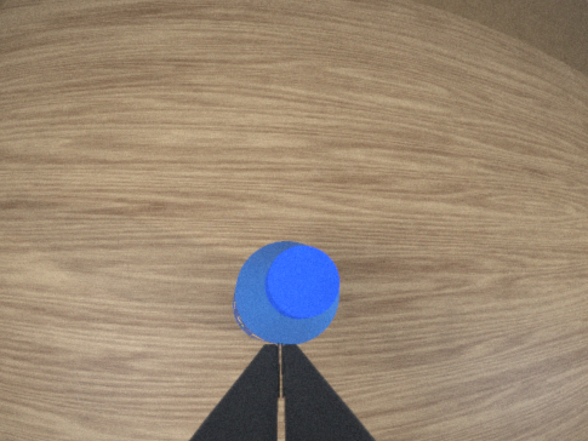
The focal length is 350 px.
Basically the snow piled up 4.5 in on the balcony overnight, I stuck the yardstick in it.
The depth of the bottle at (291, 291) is 5.4 in.
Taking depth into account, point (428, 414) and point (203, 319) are 8 in apart.
